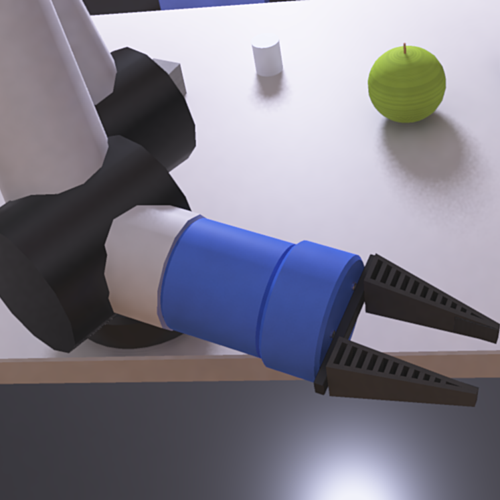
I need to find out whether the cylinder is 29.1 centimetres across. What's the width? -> Roughly 2.7 centimetres
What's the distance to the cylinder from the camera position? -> Roughly 104.4 centimetres
